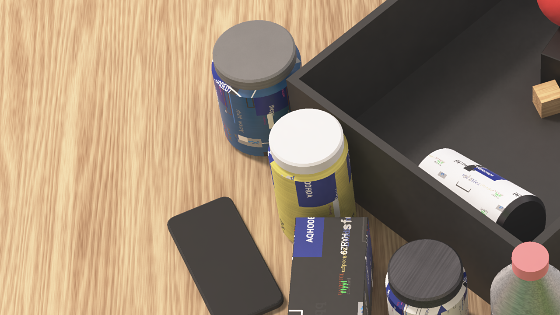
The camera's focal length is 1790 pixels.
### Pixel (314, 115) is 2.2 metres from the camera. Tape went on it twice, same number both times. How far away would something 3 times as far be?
It works out to 6.6 metres.

